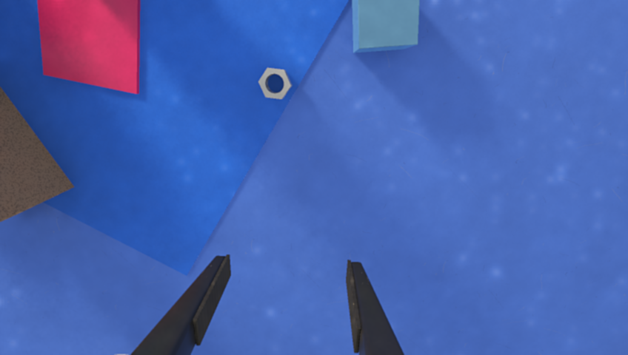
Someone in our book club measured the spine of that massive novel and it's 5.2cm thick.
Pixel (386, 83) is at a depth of 21.4cm.
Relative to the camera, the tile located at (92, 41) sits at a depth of 20.7cm.
